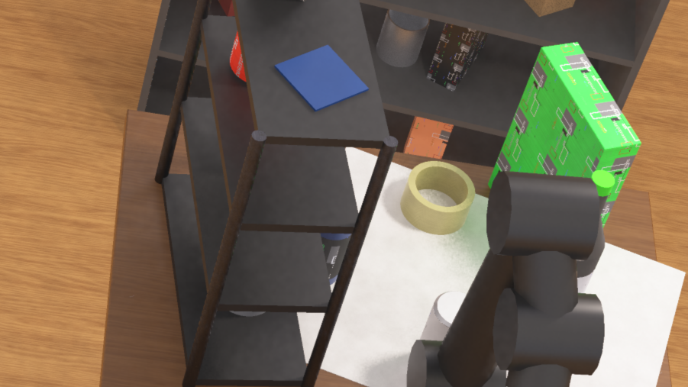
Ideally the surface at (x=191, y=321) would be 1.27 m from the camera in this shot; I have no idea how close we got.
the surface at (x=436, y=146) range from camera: 4.62 m.
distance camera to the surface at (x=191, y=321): 3.05 m.
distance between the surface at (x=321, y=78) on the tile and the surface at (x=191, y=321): 0.46 m.
